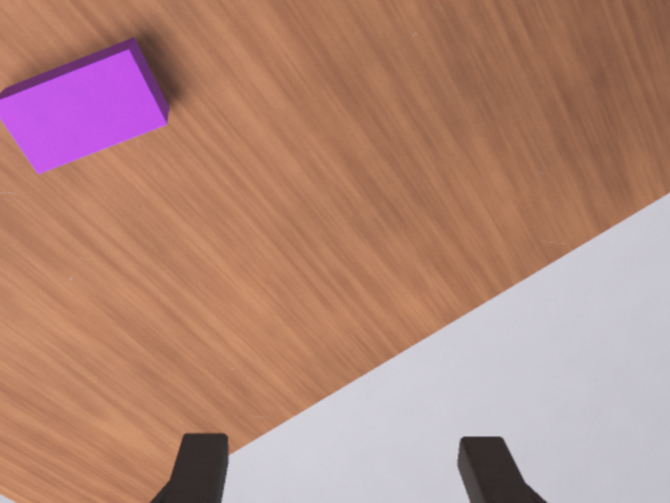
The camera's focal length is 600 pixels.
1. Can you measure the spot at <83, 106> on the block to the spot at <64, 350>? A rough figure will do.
Roughly 4 inches
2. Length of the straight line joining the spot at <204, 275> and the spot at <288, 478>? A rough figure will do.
Roughly 55 inches
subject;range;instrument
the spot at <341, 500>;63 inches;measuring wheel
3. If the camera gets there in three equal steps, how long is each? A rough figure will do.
21 inches
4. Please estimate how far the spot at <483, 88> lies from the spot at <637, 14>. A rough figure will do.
Roughly 2 inches
